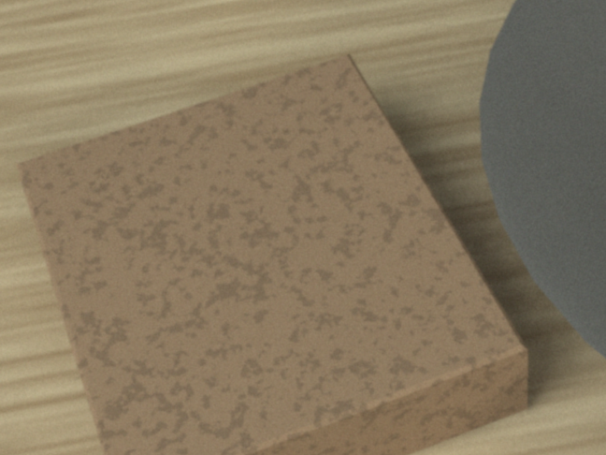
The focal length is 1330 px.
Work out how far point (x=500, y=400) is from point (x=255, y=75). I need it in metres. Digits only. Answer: 0.115
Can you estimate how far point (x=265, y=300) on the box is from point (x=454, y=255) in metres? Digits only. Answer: 0.037
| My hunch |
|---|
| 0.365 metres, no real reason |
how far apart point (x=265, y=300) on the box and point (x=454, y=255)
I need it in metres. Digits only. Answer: 0.037
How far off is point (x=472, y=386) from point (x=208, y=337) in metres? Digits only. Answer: 0.049
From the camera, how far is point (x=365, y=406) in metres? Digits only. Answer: 0.23
